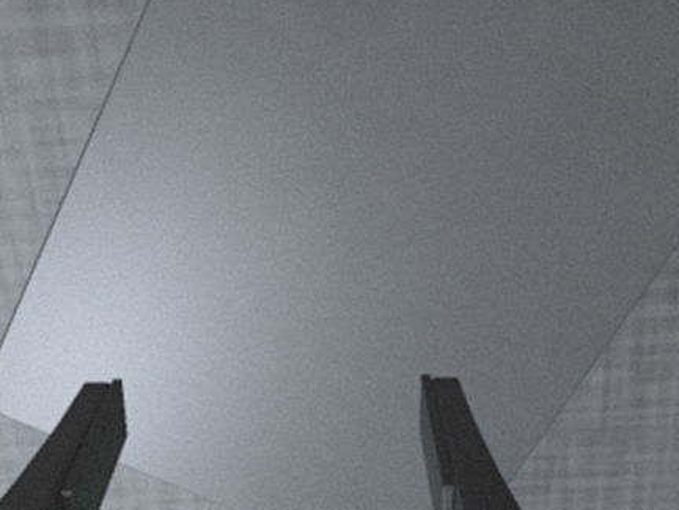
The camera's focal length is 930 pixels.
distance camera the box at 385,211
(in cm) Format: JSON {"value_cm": 22.8}
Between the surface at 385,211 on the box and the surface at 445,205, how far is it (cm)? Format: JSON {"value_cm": 1.5}
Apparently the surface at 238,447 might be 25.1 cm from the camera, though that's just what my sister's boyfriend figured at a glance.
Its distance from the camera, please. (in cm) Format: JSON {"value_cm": 25.5}
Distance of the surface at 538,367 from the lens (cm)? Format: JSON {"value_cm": 24.5}
